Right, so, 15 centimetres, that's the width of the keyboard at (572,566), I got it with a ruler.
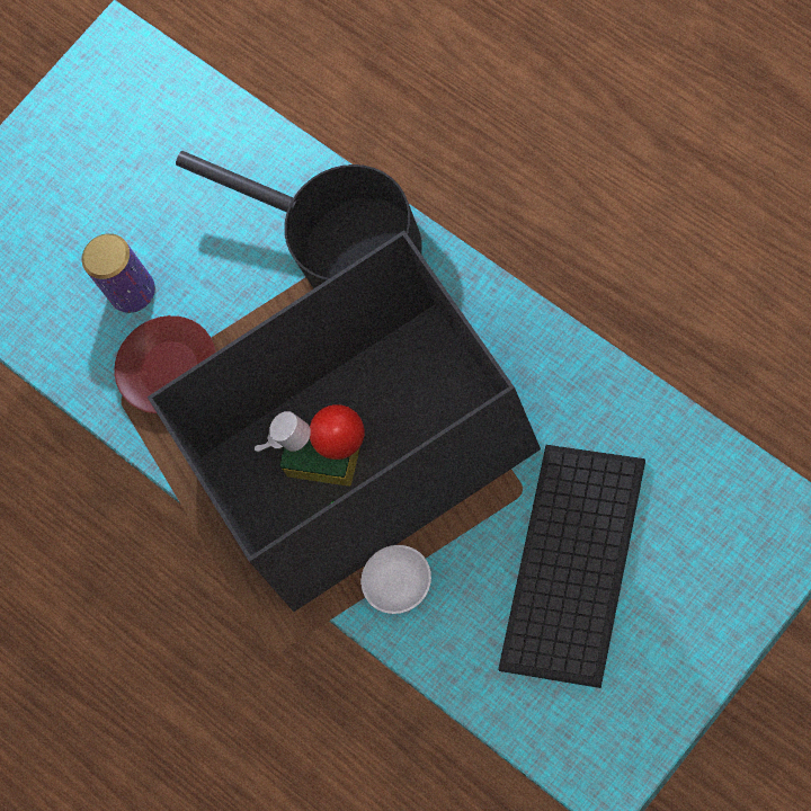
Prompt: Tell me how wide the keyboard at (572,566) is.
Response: 15 centimetres.

